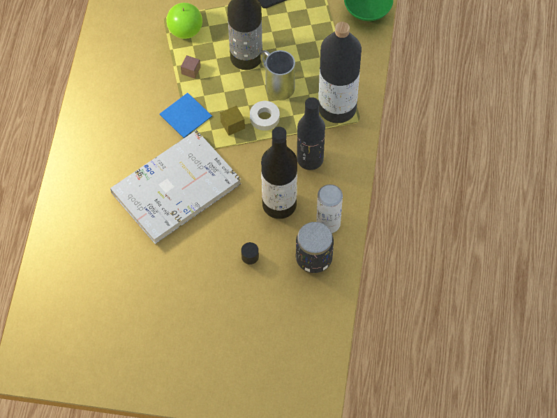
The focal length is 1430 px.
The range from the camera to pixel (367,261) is 3.9 m.
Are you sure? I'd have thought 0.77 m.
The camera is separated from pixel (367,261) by 3.9 m.
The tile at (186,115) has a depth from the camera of 3.26 m.
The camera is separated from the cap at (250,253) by 3.07 m.
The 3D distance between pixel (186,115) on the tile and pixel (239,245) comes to 0.35 m.
